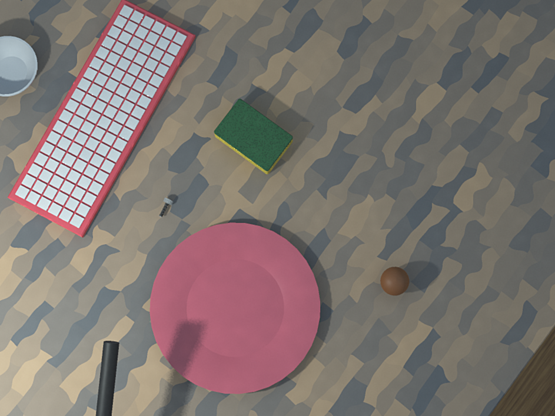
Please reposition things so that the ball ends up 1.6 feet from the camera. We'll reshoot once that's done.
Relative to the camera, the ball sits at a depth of 5.3 feet.
